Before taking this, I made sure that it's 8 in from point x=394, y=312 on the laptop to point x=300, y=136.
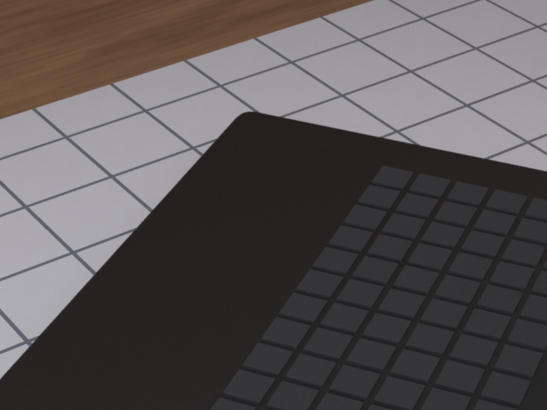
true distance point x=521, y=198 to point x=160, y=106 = 11.2 in.
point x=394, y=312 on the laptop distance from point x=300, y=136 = 8 in.
